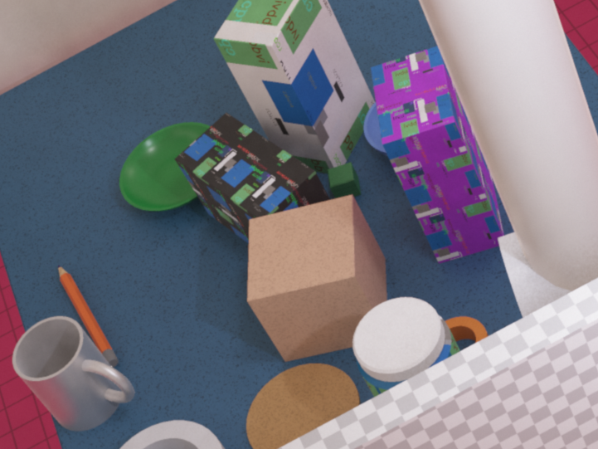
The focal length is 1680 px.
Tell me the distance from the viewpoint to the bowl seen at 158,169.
1.64 metres
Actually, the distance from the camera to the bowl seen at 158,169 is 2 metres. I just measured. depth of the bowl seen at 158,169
2 metres
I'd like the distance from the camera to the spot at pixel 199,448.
1.68 metres
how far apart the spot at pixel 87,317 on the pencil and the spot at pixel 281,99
0.33 metres
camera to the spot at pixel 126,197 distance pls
1.96 metres
